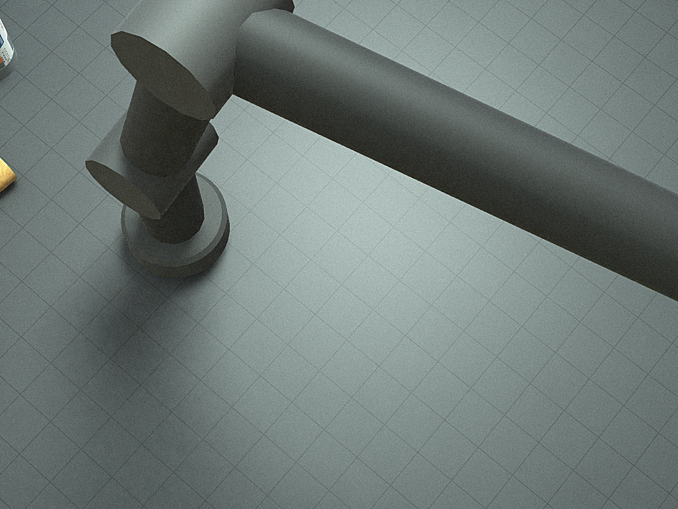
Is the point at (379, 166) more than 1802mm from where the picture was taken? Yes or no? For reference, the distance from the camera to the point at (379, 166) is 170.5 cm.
No
